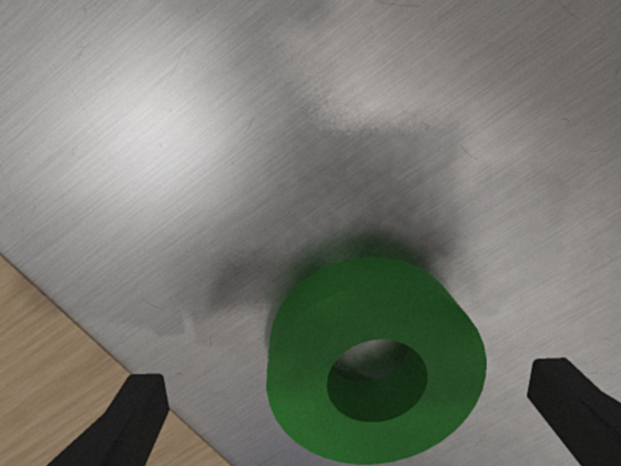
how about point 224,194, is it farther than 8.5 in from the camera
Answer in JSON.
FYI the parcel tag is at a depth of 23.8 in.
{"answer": false}
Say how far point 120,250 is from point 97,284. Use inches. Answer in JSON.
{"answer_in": 0.6}
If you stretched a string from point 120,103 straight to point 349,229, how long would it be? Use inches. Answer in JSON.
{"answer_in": 3}
